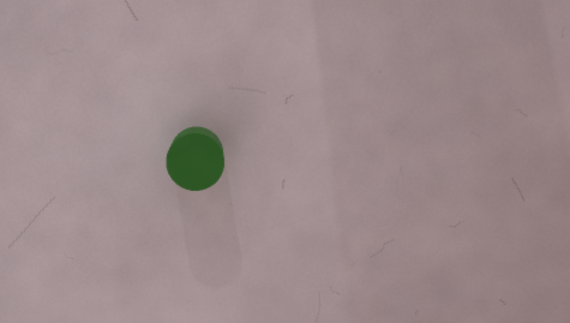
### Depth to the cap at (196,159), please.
172 millimeters.

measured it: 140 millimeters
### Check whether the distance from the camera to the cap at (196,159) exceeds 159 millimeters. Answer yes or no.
No.

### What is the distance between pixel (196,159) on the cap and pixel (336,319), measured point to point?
74 millimeters.

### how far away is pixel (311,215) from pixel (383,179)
25 millimeters.

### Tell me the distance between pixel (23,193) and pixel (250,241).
71 millimeters.

